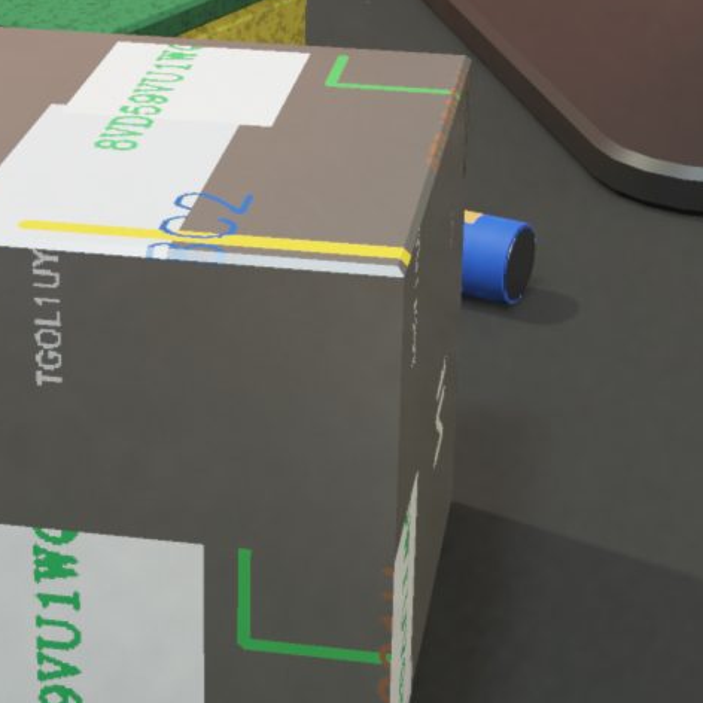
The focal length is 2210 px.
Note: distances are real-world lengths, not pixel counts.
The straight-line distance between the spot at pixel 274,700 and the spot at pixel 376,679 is 1.2 cm.
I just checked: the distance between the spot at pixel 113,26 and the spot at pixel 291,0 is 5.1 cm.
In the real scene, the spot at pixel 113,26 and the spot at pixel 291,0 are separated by 5.1 cm, point to point.
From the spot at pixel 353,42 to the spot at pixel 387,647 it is 26.8 cm.
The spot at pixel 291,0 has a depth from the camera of 40.5 cm.
